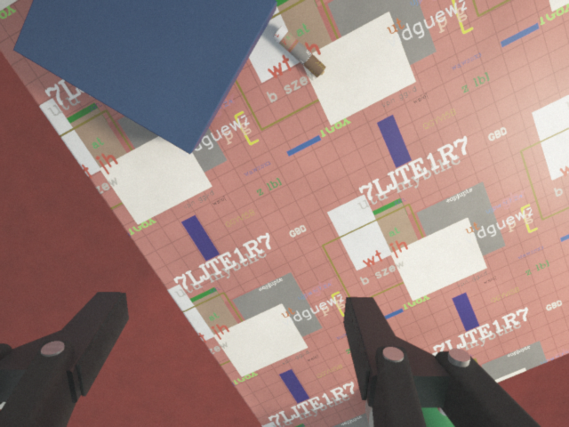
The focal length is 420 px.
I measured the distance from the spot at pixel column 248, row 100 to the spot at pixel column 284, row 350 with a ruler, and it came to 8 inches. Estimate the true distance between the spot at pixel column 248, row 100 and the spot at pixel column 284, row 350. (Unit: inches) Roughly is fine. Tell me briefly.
Based on your figure, 8 inches.
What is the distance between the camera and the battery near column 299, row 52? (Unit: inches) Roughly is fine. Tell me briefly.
Depth: 10 inches.
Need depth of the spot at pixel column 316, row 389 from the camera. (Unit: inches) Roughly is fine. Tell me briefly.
14 inches.
